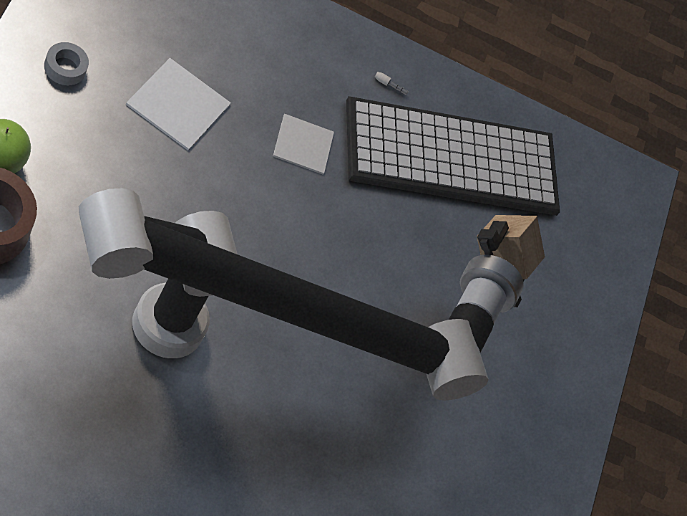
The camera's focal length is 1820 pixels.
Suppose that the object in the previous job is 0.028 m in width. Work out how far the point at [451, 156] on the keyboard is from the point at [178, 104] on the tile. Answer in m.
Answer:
0.38
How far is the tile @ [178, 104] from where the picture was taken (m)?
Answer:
2.37
